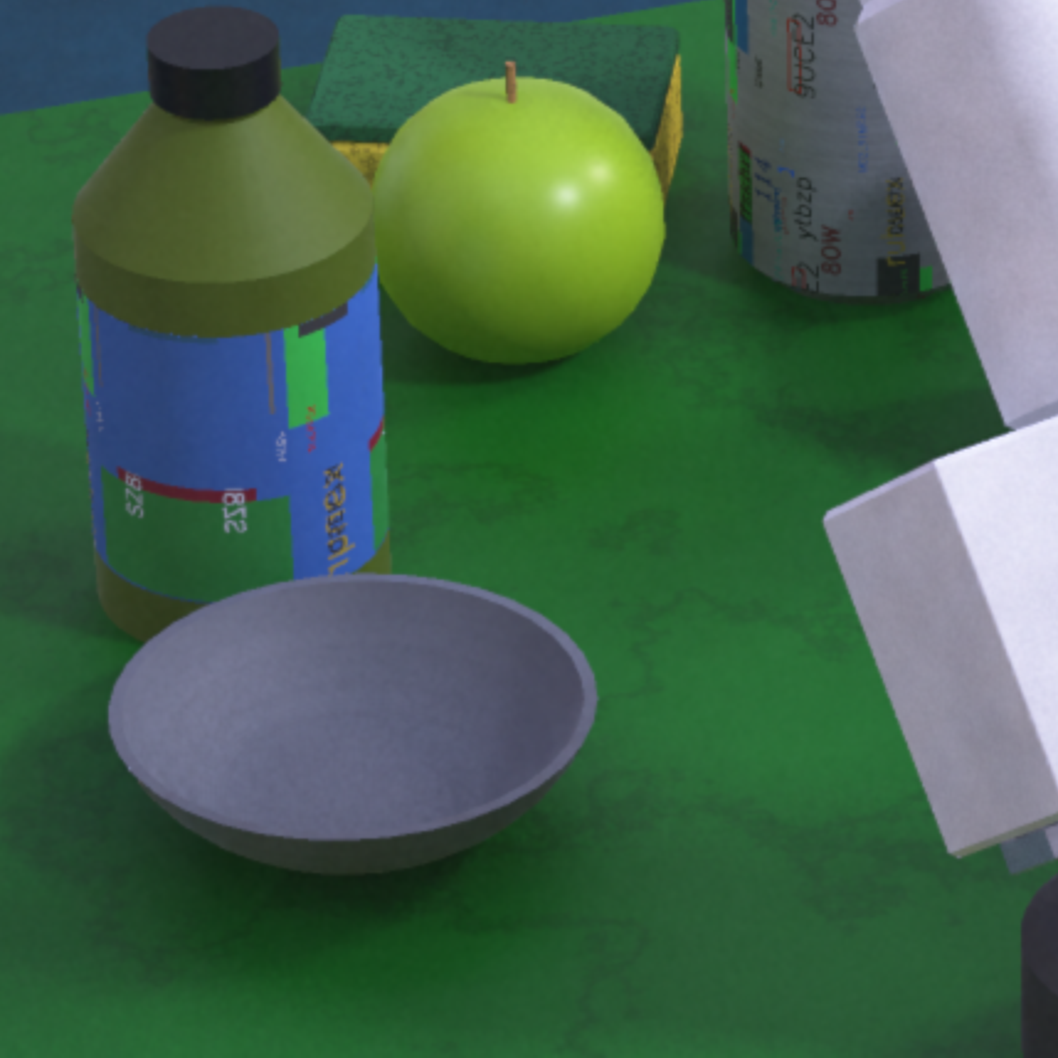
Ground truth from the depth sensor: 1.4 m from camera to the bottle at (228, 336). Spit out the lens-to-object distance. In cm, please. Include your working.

Distance from the camera ≈ 140.0 cm (given)
There's nothing to calculate: the depth is 140.0 cm.
